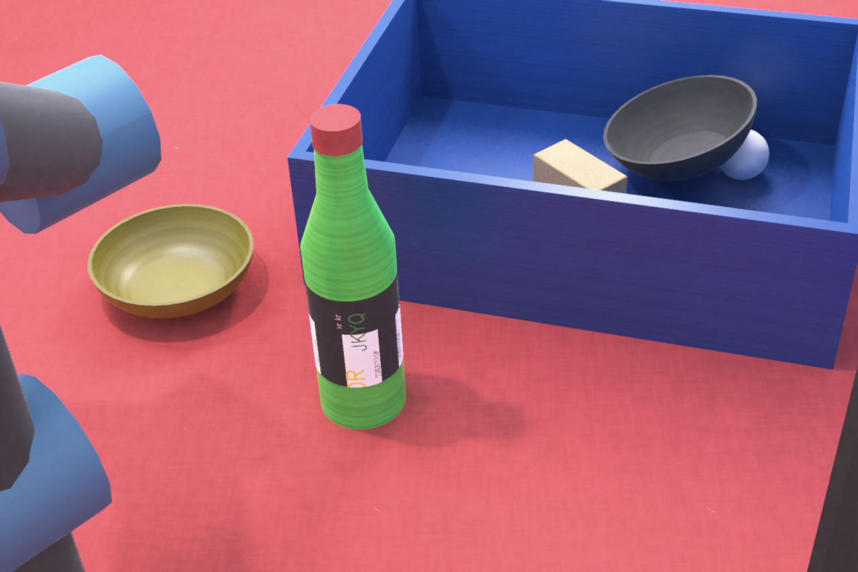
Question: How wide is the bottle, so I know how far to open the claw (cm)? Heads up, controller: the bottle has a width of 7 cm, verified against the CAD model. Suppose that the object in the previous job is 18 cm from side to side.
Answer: 7 cm

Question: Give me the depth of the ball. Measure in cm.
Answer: 123.3 cm

